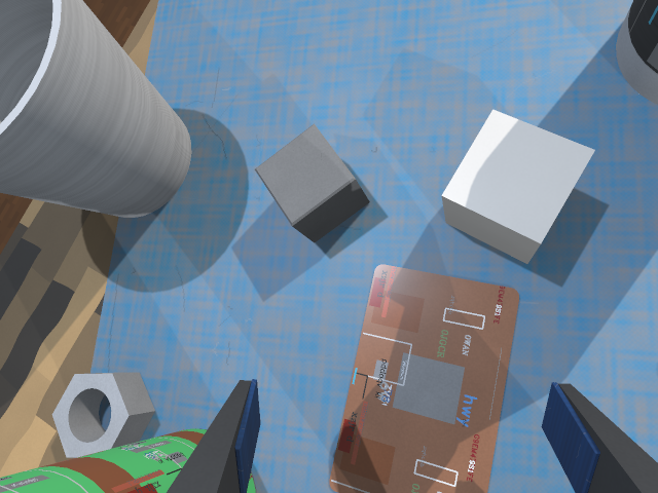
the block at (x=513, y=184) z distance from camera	15 centimeters
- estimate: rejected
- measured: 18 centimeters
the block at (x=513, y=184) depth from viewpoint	18 centimeters
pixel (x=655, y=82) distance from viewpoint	20 centimeters
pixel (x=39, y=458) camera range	26 centimeters
